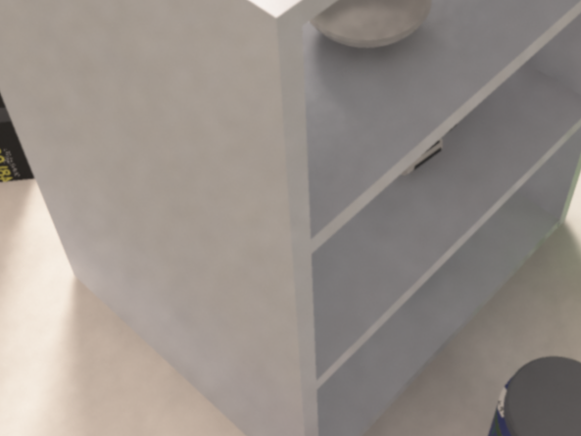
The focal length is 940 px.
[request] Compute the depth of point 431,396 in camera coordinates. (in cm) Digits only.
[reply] 78.5
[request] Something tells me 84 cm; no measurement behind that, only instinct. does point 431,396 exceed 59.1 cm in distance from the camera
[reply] yes
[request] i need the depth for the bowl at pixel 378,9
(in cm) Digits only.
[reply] 57.2
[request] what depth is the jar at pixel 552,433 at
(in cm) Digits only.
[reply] 66
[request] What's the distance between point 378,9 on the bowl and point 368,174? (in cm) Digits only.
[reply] 12.7
